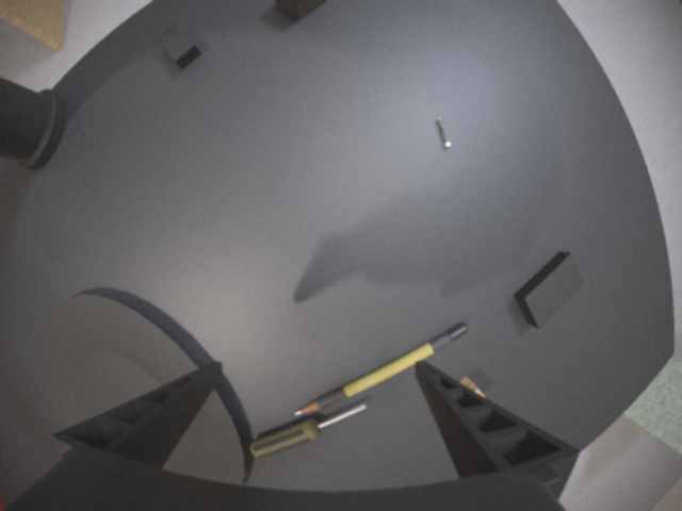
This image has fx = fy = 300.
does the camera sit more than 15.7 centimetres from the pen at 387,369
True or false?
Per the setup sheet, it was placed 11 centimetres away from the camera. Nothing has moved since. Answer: false
